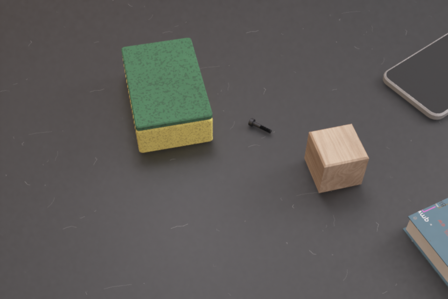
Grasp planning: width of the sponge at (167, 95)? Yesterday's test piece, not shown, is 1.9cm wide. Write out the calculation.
Distance from the camera ≈ 57.9 cm
Opposite edges: (130, 100), (204, 87)
Span in pixels = √((204 − 130)² + (100 − 87)²) = 75 px
Focal length ≈ 640 px
Actual span = distance from the camera × span in pixels / focal length = 57.9 × 75 / 640 = 6.8 cm
